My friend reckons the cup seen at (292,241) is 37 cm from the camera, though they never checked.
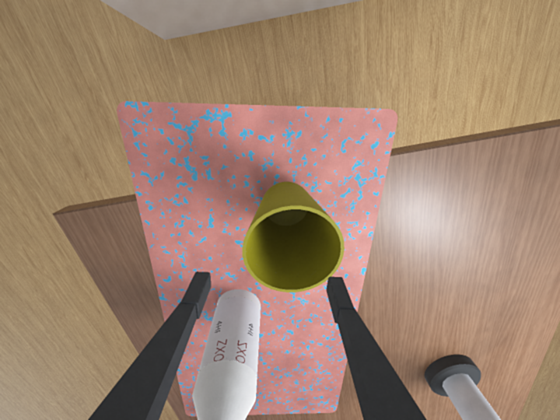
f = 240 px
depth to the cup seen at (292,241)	28 cm
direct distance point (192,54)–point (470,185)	86 cm
